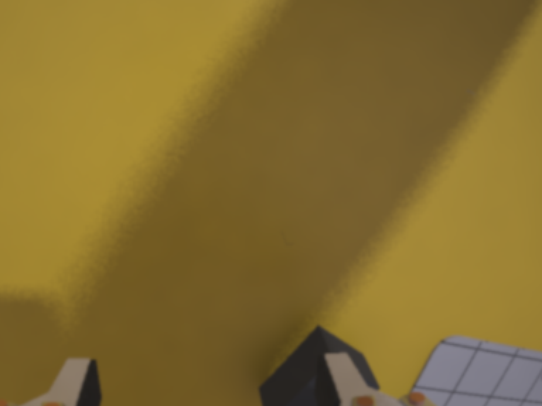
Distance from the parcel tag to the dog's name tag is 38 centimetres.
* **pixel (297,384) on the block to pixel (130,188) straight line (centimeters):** 9
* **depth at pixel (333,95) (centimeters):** 17
